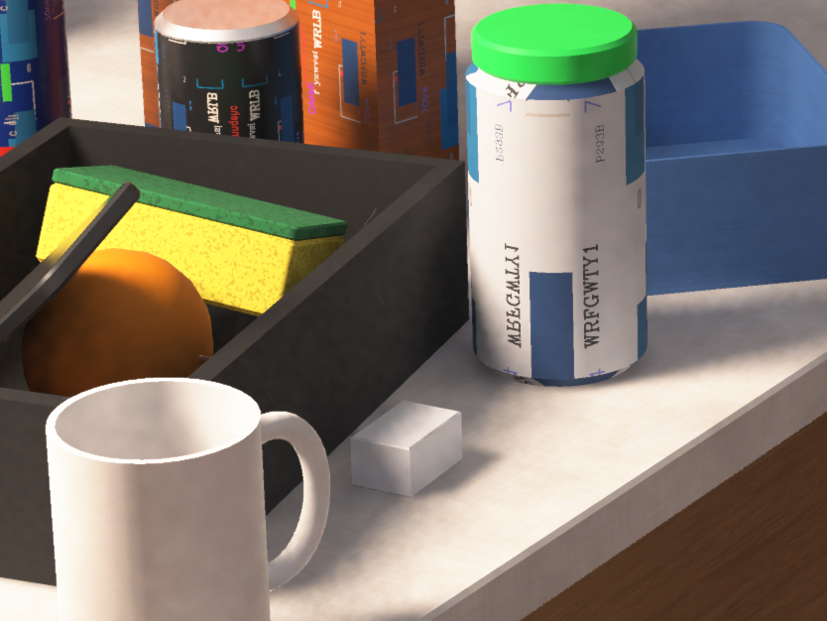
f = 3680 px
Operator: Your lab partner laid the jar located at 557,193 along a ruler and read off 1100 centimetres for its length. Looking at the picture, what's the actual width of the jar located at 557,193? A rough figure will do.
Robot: 7 centimetres
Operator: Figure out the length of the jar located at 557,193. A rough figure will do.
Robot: I think there's been a mix-up: it looks like 16 centimetres, not 1100 centimetres.
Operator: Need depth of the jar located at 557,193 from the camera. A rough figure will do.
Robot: 153 centimetres
